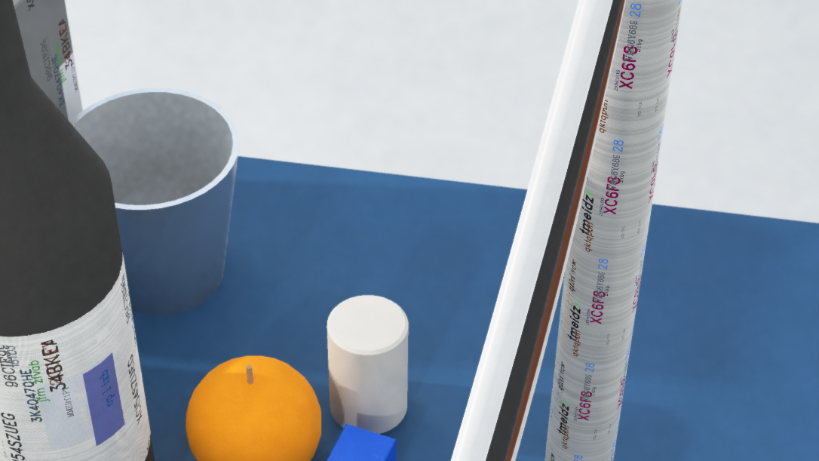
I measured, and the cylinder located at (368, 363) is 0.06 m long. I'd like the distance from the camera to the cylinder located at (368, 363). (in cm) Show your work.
Real size = 6.0 cm (from the question)
Edges: (367, 295), (367, 429)
Size in pixels = 429 - 295 = 134 px
Focal length ≈ 1730 px
Distance from the camera = focal length × real size / size in pixels = 1730 × 6.0 / 134 = 77.5 cm
